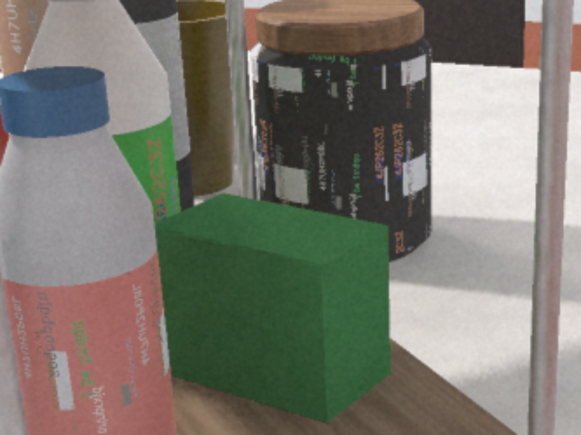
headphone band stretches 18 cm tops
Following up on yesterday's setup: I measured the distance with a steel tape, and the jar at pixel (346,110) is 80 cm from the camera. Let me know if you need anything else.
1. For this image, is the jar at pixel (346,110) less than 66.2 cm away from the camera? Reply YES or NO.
NO
